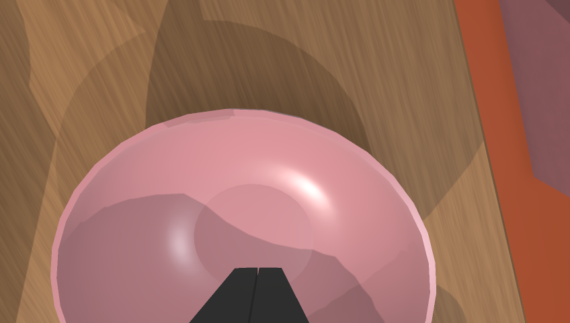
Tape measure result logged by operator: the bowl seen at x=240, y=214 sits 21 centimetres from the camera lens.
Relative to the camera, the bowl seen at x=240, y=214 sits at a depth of 21 centimetres.
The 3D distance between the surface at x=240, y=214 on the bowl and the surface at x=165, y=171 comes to 4 centimetres.
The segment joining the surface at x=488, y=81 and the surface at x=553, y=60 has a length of 14 centimetres.
